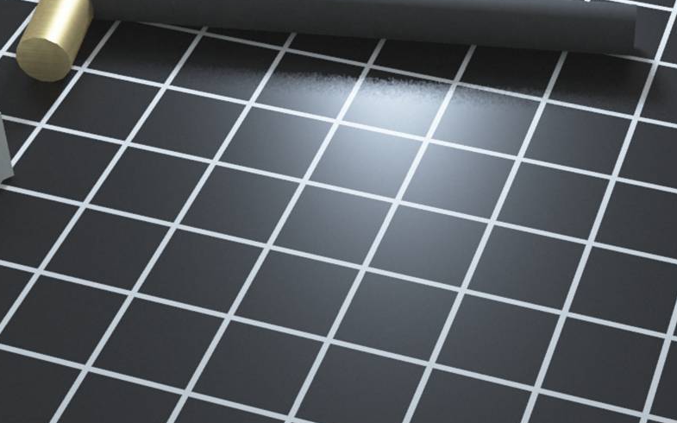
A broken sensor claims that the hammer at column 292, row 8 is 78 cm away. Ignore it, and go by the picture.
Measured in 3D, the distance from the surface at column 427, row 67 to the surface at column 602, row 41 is 8.5 cm.
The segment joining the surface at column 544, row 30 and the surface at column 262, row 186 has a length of 16 cm.
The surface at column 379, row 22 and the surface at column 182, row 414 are 24.7 cm apart.
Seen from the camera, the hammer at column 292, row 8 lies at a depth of 87.3 cm.
